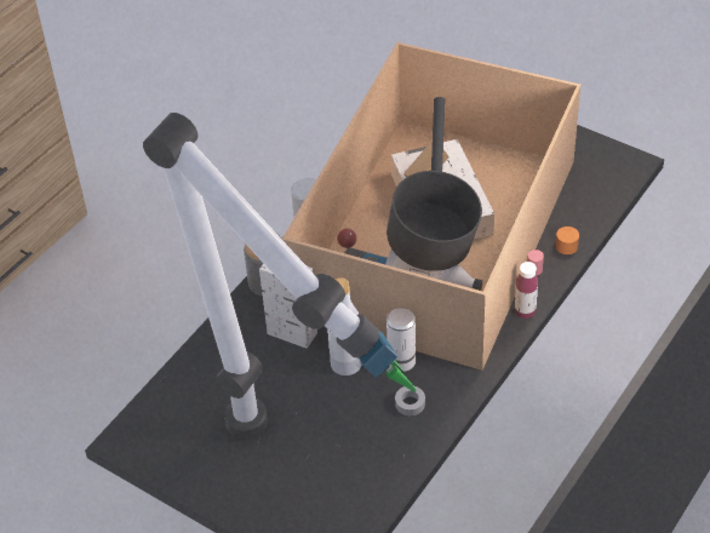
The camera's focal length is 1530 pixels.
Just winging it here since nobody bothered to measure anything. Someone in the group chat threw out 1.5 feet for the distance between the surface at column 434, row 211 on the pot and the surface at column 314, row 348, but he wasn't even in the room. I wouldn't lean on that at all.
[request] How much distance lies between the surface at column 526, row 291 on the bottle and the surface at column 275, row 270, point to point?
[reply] 2.4 feet
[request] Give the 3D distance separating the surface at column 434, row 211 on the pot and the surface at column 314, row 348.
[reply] 1.2 feet
